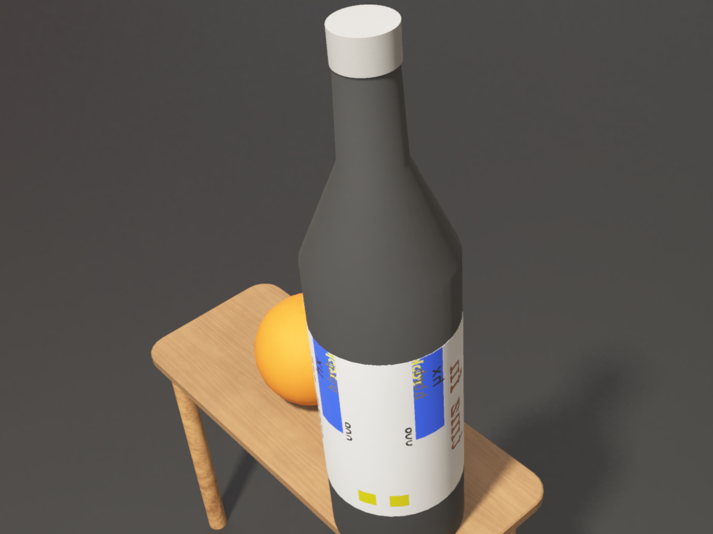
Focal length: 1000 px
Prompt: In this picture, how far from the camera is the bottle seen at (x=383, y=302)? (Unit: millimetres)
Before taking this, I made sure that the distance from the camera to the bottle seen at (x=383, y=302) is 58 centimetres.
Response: 580 mm.

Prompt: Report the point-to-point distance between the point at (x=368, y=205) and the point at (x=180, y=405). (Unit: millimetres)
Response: It comes to 454 mm.

